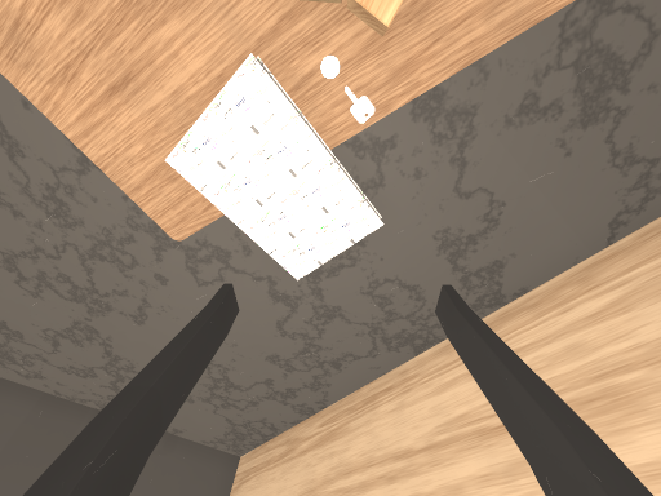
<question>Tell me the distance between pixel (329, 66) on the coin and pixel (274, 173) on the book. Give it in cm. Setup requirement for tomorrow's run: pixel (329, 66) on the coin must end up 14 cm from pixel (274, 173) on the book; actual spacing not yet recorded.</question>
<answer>about 12.8 cm</answer>
